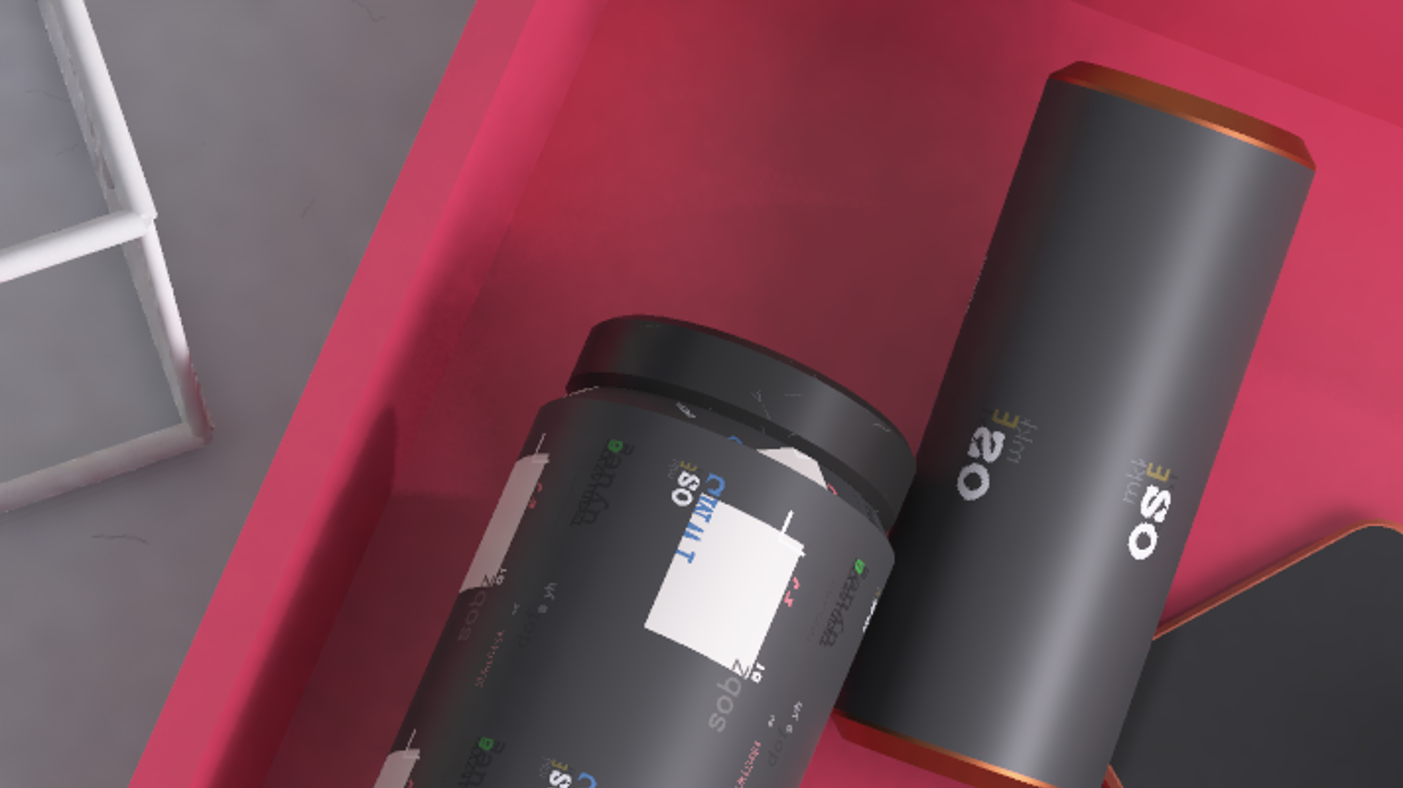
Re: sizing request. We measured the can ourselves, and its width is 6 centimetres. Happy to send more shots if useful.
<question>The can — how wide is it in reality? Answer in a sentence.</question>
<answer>The width of the can is 6 centimetres.</answer>
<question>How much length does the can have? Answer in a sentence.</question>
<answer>The span of the can along its longest direction is 15 centimetres.</answer>
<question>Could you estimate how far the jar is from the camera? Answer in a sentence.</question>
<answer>The depth of the jar is 182 centimetres.</answer>
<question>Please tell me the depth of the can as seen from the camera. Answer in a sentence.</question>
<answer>The depth of the can is 186 centimetres.</answer>
